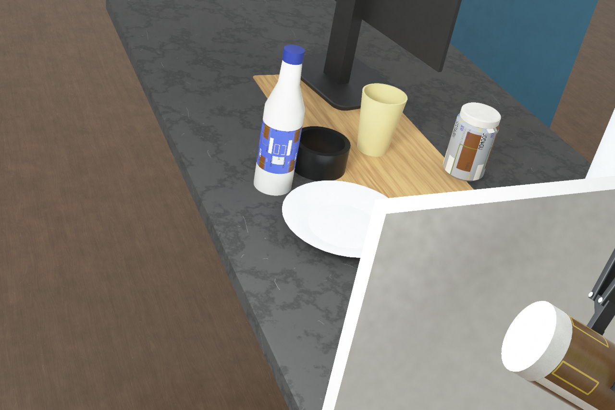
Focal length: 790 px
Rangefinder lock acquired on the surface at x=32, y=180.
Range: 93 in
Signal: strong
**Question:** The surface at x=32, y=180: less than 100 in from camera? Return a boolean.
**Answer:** true

